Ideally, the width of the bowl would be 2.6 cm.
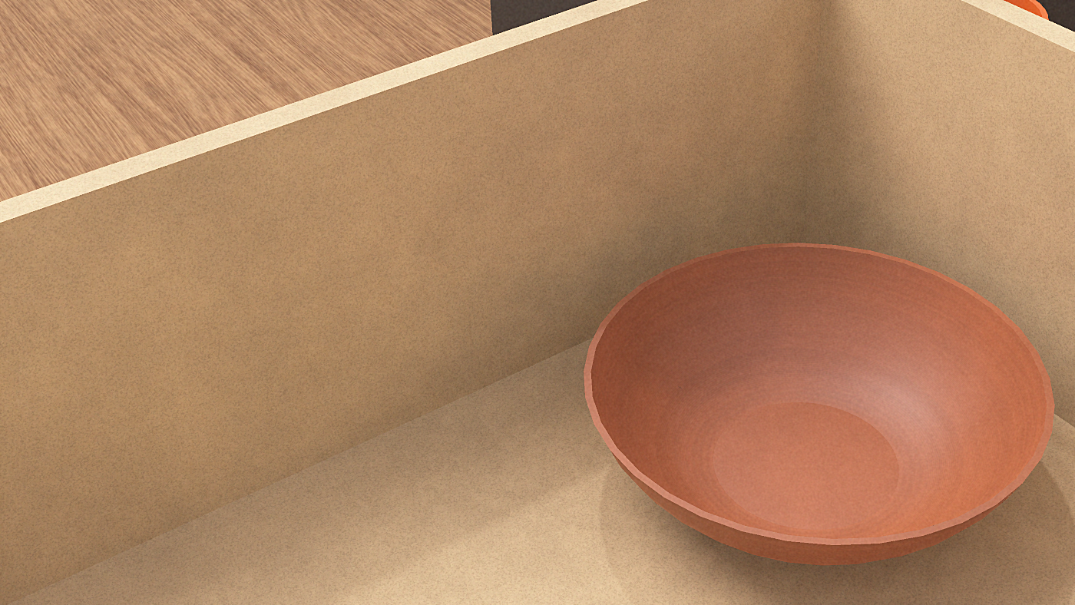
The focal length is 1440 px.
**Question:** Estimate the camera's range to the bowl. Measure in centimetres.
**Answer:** That's 64.6 cm.

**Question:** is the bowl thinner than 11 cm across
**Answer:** No.

